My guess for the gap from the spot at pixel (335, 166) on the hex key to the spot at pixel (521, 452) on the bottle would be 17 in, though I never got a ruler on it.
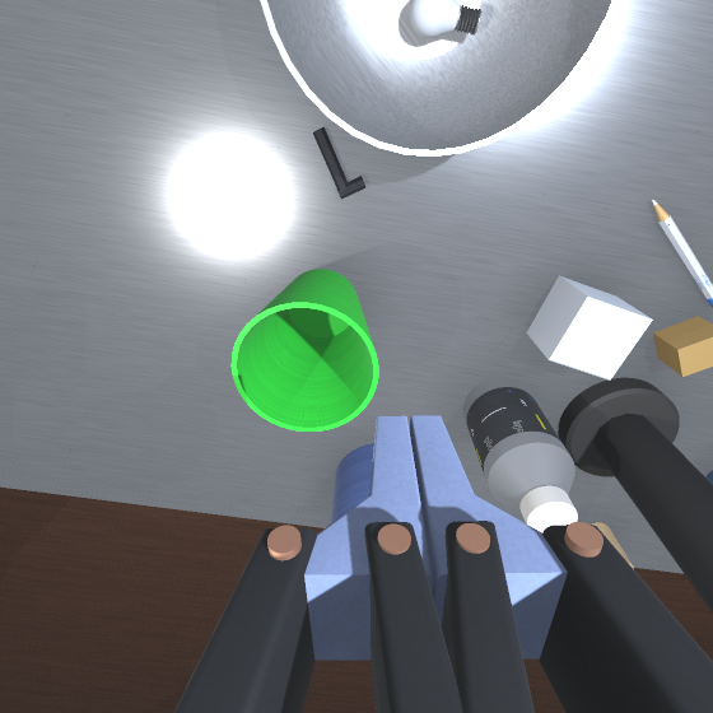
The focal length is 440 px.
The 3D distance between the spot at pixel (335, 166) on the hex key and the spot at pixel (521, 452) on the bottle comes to 8.7 in.
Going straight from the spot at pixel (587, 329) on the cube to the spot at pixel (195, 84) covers 11.5 in.
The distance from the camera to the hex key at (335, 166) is 11.1 in.
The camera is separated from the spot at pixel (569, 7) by 8.6 in.
